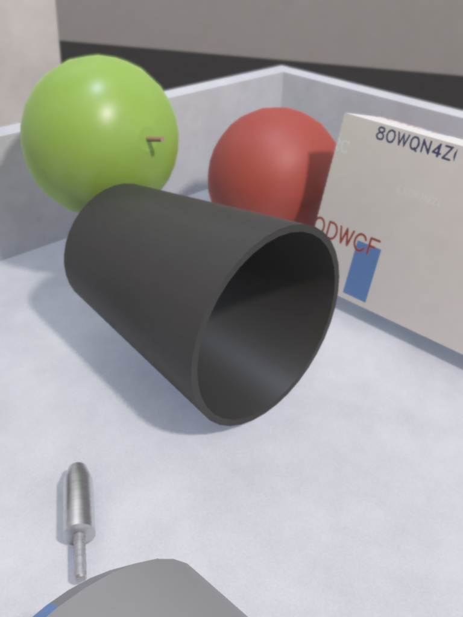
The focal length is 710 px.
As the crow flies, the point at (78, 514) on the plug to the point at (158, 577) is 10 centimeters.
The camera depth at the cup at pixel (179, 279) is 26 centimeters.
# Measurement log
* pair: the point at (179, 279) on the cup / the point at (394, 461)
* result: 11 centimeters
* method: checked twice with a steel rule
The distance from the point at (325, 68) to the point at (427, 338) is 327 centimeters.
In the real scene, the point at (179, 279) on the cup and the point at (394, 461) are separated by 11 centimeters, point to point.
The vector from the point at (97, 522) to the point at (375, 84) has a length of 319 centimeters.
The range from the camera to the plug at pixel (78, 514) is 24 centimeters.
